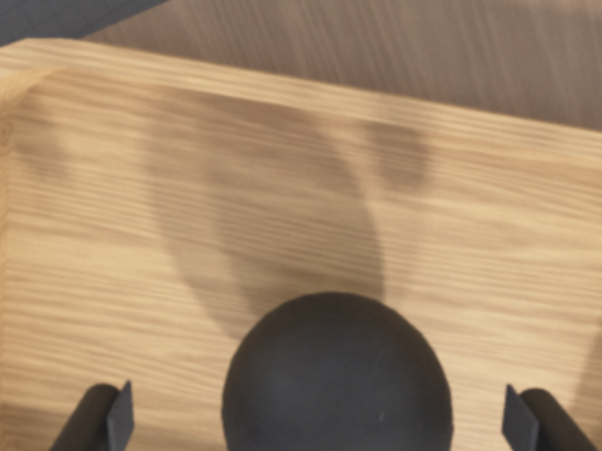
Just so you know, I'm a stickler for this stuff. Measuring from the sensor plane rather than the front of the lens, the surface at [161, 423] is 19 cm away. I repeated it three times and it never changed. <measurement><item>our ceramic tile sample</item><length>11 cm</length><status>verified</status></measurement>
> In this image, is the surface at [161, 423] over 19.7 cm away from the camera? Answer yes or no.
no
